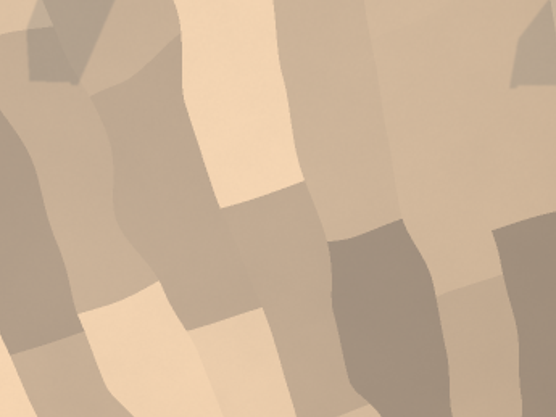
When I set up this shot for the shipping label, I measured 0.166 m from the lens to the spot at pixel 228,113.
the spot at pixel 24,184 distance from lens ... 0.164 m
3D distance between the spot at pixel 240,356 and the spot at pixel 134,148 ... 0.06 m
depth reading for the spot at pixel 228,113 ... 0.166 m
